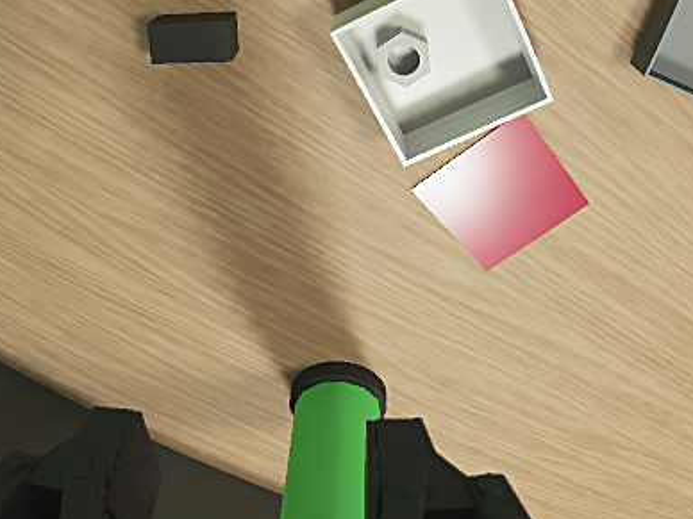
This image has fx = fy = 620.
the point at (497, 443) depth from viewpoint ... 0.62 metres
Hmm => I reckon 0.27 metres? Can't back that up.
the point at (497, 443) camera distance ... 0.62 metres
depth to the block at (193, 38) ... 0.36 metres
